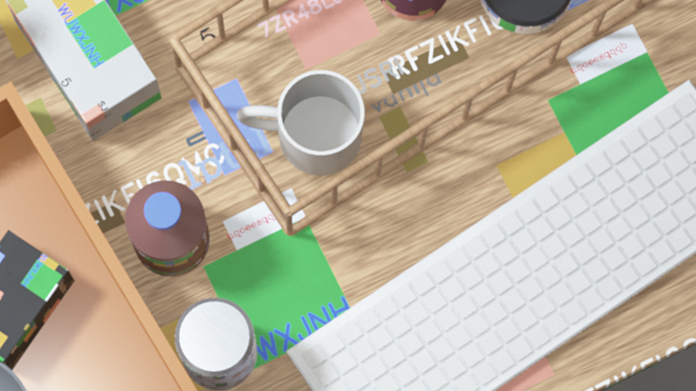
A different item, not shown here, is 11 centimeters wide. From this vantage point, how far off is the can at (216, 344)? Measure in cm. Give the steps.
Actual size ~ 6.5 cm
Edges: (180, 358), (252, 329)
Size in the image = sqrt((252 - 180)**2 + (358 - 329)**2) = 78 px
Focal length ~ 2590 px
Distance from the camera = focal length * actual size / size in the image = 2590 * 6.5 / 78 = 215.8 cm
